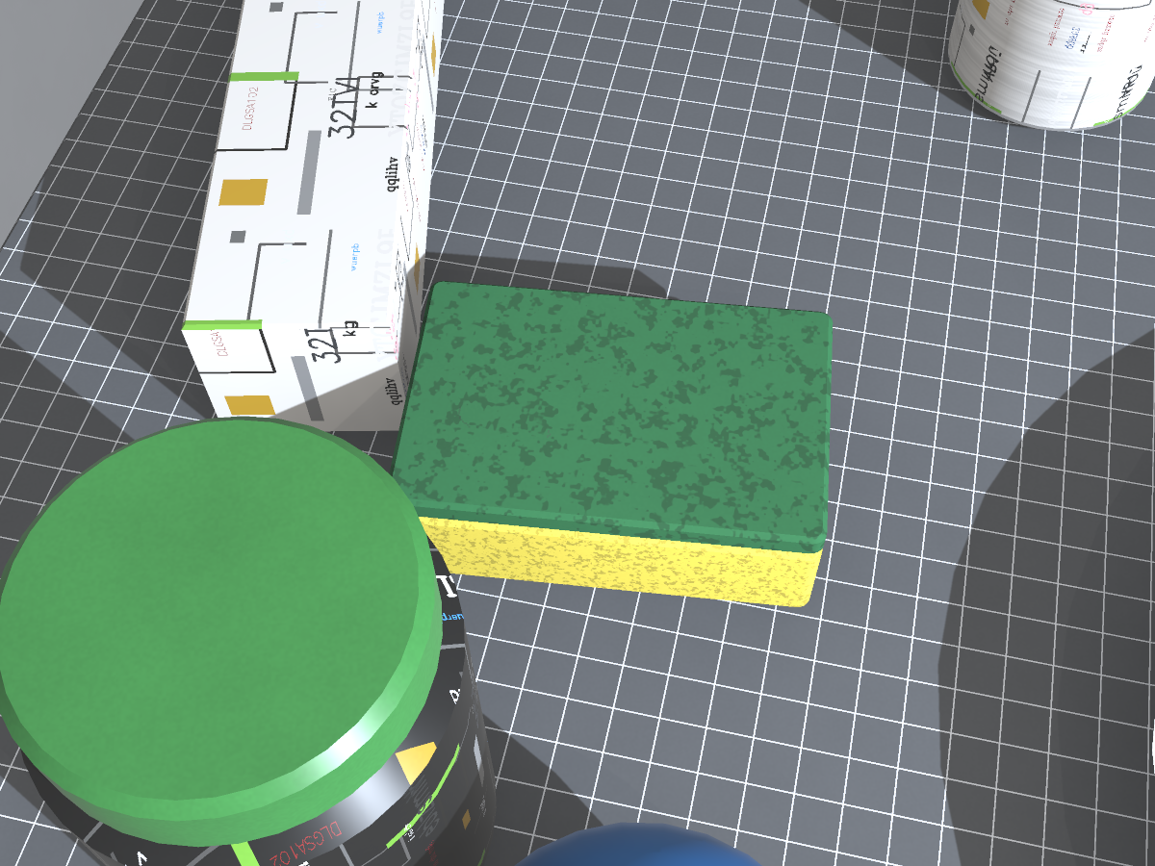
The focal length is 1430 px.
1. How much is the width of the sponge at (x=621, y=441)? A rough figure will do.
roughly 9 cm
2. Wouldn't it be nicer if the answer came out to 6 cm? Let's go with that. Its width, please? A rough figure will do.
Maybe 9 cm.
